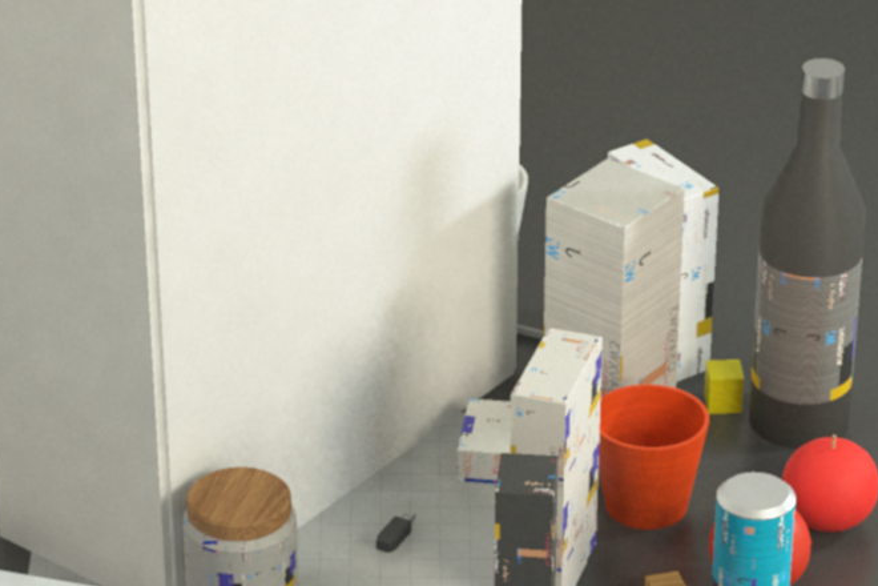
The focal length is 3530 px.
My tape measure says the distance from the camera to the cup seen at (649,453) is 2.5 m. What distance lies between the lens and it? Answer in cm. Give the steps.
Distance from the camera ≈ 250.0 cm (given)
There's nothing to calculate: the depth is 250.0 cm.
